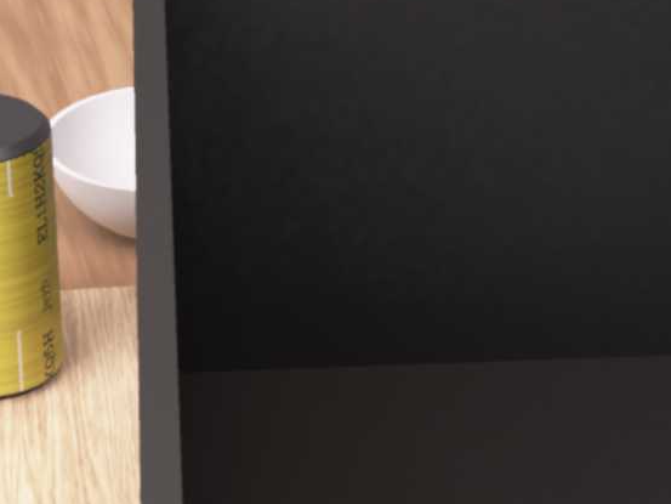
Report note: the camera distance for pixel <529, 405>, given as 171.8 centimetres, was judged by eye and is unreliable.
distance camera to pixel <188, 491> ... 139.3 centimetres
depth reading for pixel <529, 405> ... 145.4 centimetres
